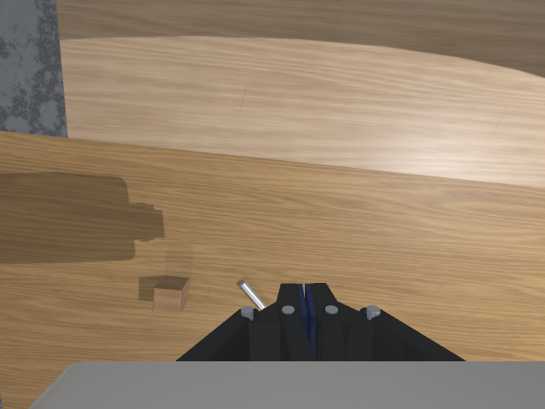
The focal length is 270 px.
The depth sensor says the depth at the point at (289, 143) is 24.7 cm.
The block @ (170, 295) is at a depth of 25 cm.
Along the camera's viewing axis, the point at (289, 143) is 24.7 cm out.
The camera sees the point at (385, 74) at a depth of 23.5 cm.
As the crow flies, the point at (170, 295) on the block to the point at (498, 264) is 32.9 cm.
